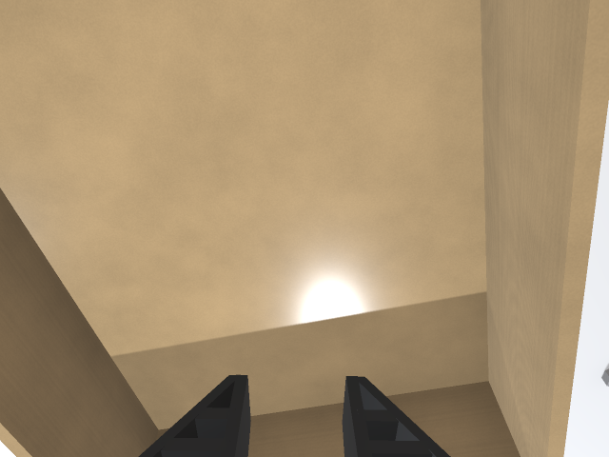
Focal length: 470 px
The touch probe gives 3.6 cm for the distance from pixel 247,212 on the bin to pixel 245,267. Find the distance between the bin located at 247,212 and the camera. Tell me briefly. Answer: Depth: 24.7 cm.
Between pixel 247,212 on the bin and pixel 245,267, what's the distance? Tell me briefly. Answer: 3.6 cm, as you mentioned.
